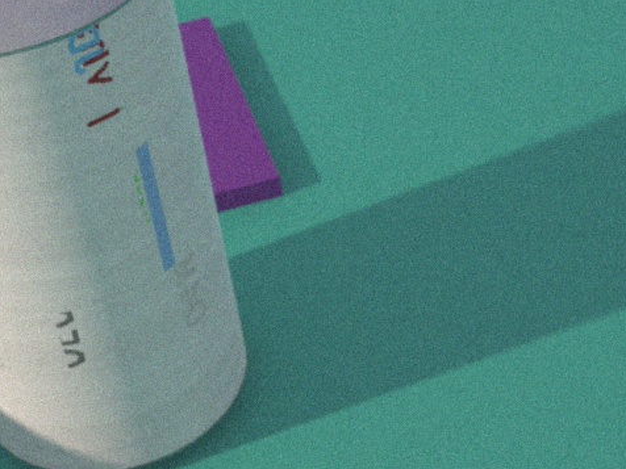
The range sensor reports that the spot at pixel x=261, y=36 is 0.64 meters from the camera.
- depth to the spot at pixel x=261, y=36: 0.64 meters
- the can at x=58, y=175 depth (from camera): 0.386 meters
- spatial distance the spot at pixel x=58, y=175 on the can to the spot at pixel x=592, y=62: 0.269 meters
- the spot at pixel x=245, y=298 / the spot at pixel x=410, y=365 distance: 0.064 meters
